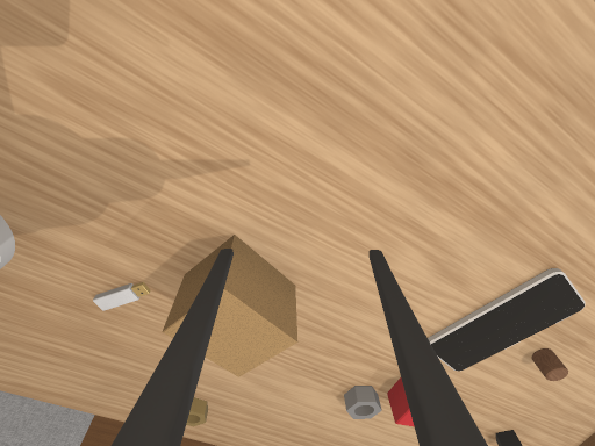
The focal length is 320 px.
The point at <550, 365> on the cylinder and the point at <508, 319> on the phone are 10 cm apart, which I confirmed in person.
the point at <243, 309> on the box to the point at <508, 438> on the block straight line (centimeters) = 55
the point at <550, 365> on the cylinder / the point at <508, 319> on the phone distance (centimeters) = 10
